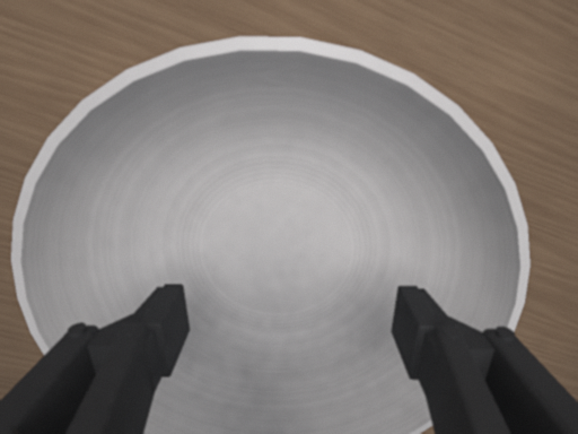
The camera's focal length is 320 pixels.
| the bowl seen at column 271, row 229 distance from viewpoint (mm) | 153 |
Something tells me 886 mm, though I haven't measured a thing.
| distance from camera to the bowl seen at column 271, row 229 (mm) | 153 |
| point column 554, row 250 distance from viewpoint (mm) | 163 |
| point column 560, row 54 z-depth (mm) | 128 |
